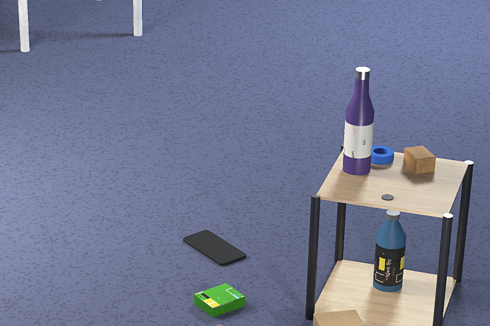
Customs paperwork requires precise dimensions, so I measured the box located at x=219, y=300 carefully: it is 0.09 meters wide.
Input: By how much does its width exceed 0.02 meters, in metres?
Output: 0.07 meters
